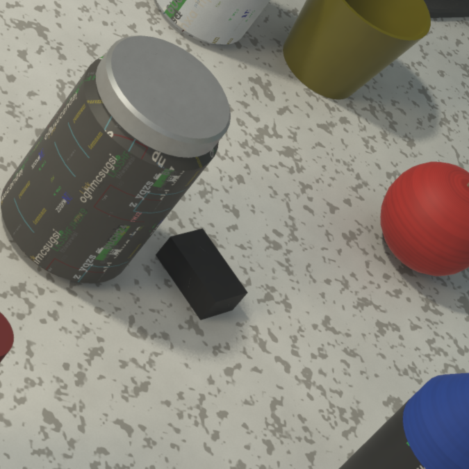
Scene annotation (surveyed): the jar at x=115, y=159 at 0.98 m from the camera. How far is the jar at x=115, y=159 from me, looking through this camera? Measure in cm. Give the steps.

Distance from the camera ≈ 98.0 cm, as given
So the depth is 98.0 cm.
